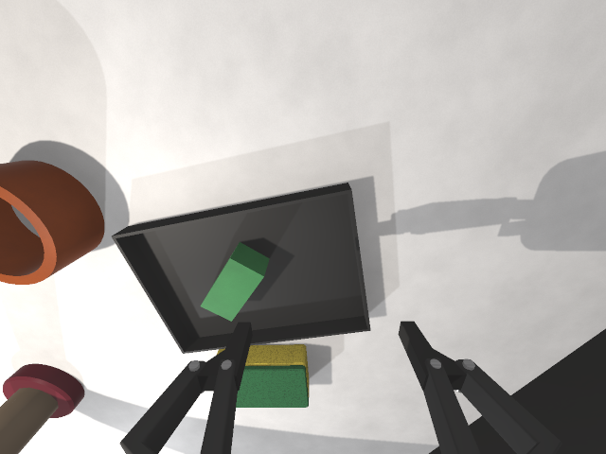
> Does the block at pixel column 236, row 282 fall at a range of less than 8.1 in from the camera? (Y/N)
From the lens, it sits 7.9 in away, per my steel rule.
Y.
